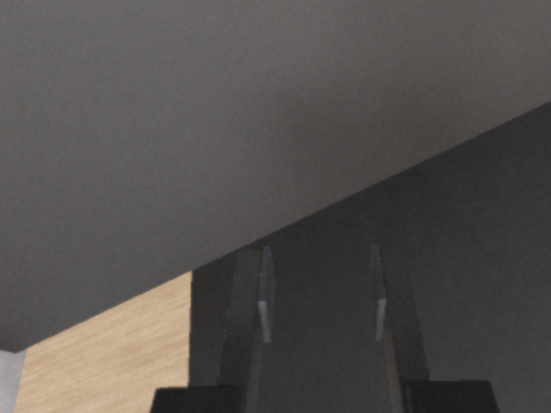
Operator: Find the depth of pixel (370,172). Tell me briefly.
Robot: Close to 398mm.
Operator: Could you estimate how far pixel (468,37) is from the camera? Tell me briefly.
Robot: Close to 301mm.
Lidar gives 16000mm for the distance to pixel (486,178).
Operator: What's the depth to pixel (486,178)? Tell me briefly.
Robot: Roughly 680mm. The 16000mm figure must have the wrong number or unit.
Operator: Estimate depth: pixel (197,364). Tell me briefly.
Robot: 861mm from the camera.
